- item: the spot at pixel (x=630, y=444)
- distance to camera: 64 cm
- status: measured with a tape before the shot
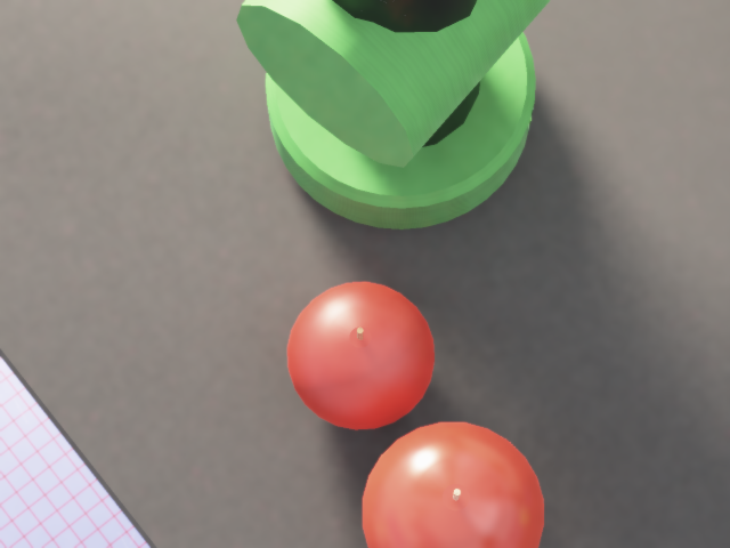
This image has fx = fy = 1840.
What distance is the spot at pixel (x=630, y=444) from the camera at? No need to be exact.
64 cm.
